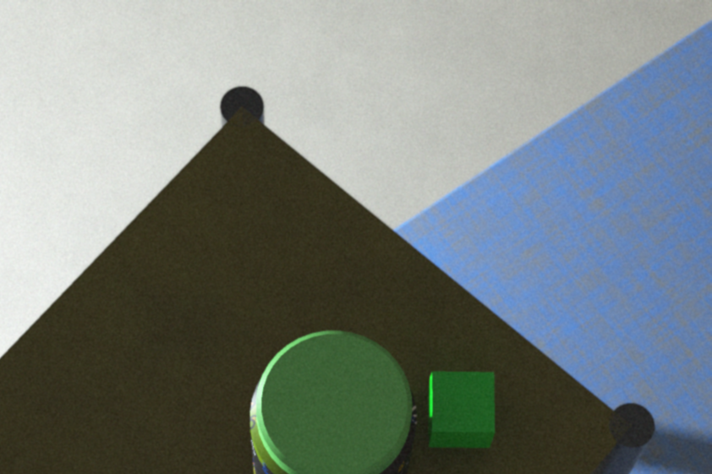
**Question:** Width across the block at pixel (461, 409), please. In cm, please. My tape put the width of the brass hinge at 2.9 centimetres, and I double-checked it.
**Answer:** 2.8 centimetres

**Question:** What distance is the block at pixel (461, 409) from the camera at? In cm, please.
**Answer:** 94 centimetres

